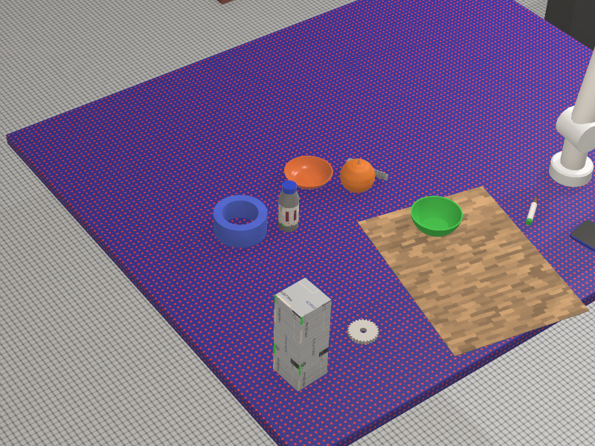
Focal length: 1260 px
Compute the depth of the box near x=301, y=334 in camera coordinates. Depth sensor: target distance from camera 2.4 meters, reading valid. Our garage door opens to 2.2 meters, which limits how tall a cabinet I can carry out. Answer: 2.4 meters
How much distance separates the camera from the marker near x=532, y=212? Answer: 2.91 meters
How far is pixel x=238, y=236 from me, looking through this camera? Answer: 2.79 meters
